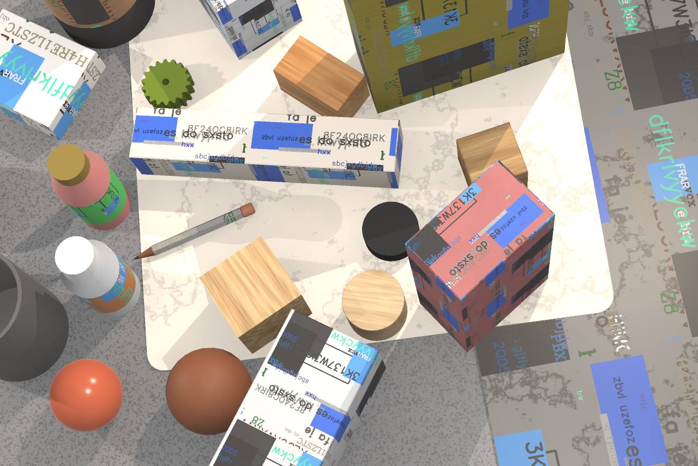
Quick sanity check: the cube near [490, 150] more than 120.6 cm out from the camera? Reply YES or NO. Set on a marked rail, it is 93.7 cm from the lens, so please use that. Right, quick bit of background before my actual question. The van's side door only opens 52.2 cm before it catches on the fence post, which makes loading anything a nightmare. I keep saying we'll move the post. NO
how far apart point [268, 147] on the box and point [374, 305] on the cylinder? about 14.8 cm
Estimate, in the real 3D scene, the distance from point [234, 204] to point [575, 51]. about 86.4 cm
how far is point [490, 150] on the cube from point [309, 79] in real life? about 15.1 cm
